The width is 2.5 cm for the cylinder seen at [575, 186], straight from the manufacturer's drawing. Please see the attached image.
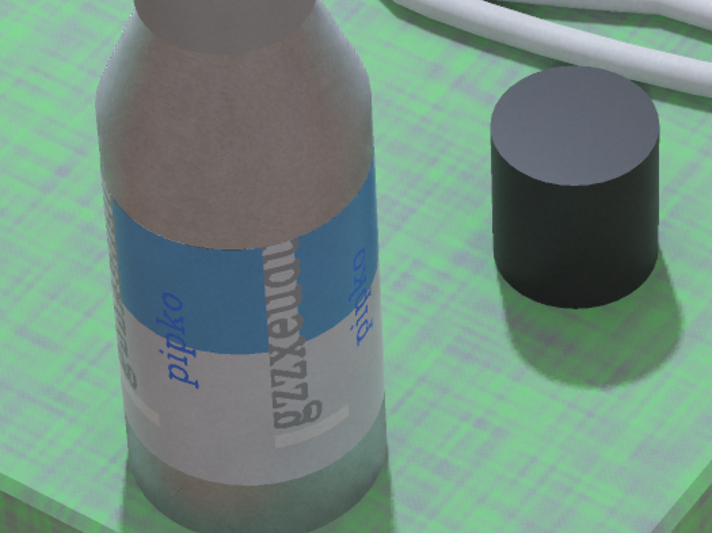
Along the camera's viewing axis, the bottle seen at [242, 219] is 75.4 cm out.
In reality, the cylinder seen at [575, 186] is 2.5 cm wide.
